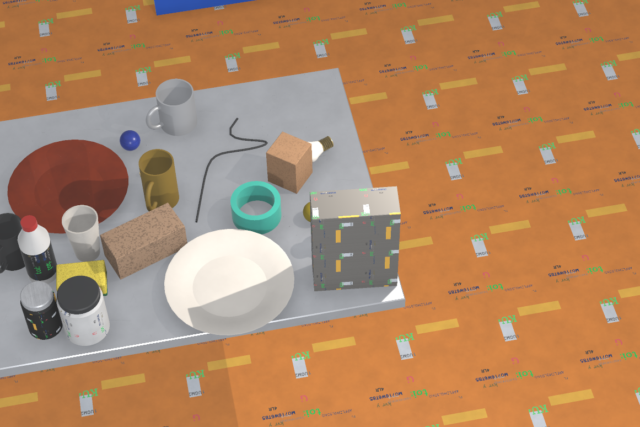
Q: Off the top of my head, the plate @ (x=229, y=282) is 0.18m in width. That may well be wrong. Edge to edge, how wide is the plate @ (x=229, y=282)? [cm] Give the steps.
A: Depth ≈ 270.3 cm
Edge pixels: (164, 282), (294, 282)
Size in pixels = 294 − 164 = 130 px
Focal length ≈ 1410 px
Real size = depth × size in pixels ÷ focal length = 270.3 × 130 ÷ 1410 = 24.9 cm
